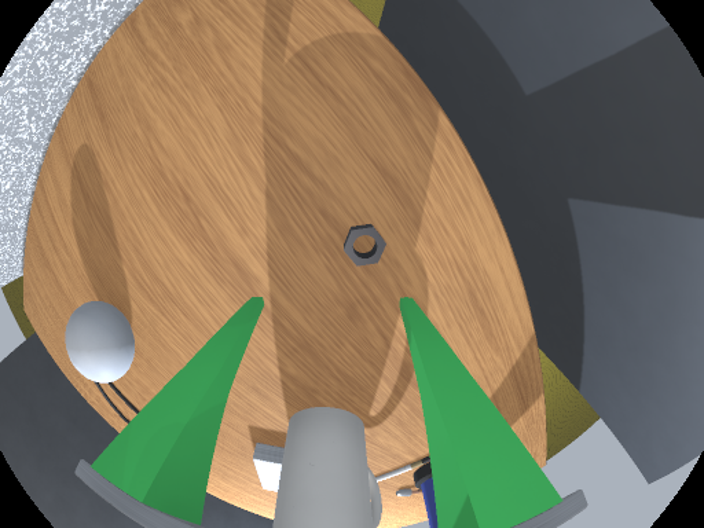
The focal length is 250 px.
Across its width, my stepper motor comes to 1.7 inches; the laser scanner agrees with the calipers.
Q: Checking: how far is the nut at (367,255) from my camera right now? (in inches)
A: 5.2
